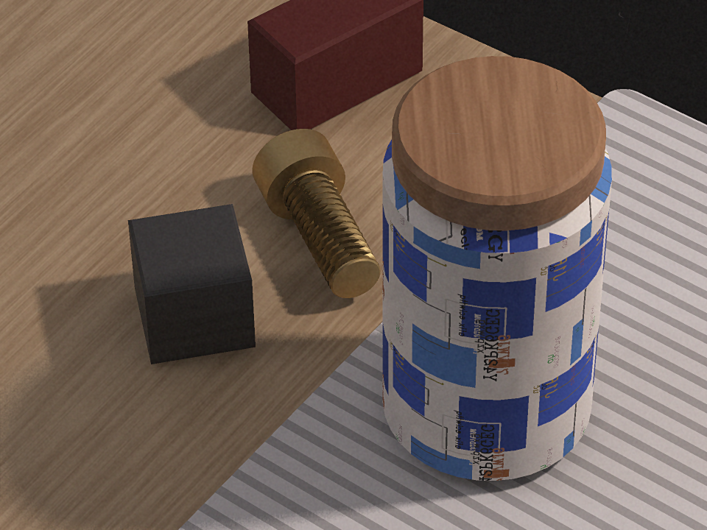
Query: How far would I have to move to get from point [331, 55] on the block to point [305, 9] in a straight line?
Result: Approx. 2.3 centimetres.
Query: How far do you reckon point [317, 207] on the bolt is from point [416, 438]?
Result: Approx. 11 centimetres.
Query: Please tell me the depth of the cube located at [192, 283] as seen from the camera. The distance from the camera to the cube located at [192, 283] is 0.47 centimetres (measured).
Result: Roughly 91.9 centimetres. The 0.47 centimetres figure must have the wrong number or unit.
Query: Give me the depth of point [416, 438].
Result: Approx. 89.6 centimetres.
